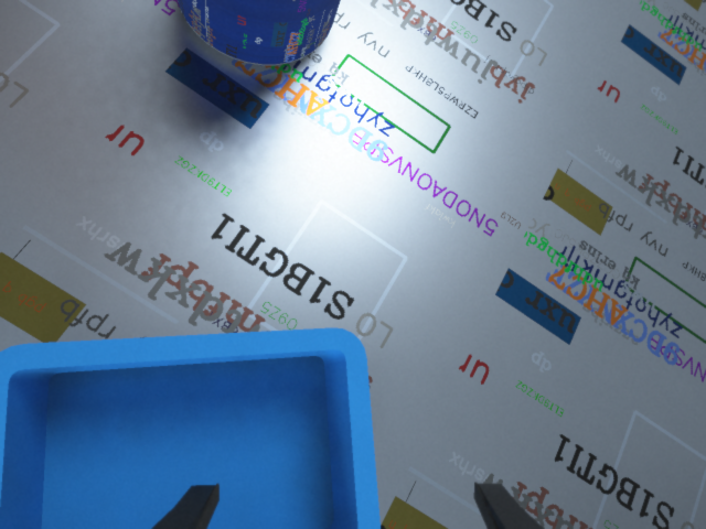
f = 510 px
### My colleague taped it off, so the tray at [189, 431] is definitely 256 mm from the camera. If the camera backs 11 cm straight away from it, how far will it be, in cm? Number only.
36.6

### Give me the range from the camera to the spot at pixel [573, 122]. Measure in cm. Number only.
36.9

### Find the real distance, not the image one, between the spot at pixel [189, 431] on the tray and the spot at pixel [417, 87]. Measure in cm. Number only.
25.3

